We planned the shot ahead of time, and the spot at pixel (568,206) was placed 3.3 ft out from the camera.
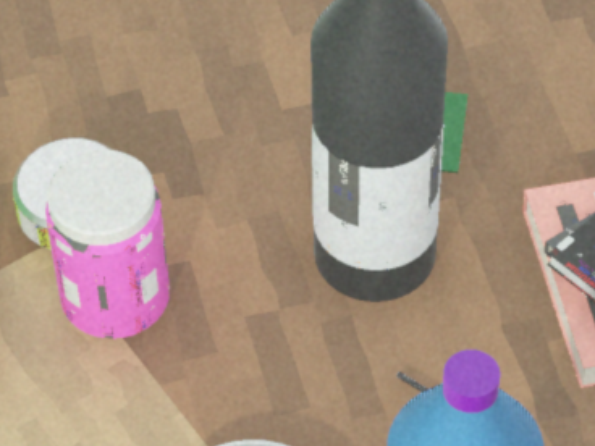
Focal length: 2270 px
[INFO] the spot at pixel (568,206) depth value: 3.3 ft.
